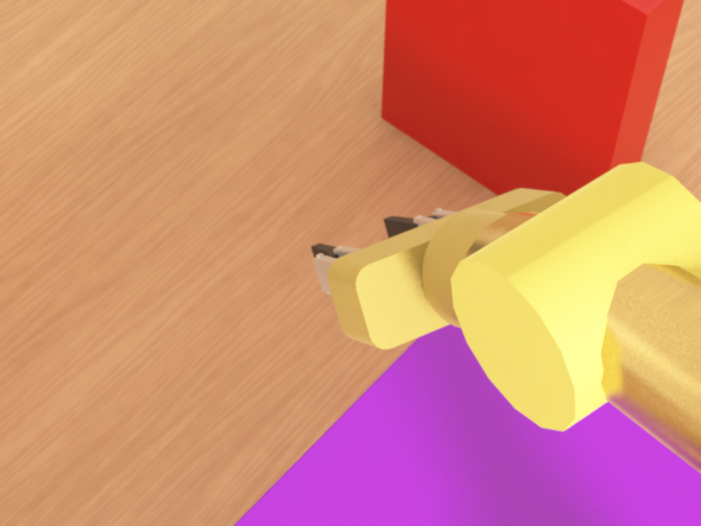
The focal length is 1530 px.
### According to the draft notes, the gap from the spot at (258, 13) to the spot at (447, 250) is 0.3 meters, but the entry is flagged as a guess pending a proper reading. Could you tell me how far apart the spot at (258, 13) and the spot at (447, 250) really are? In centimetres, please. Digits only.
176

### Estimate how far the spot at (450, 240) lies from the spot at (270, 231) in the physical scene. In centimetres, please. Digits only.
145.8

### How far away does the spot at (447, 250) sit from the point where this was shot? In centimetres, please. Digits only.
85

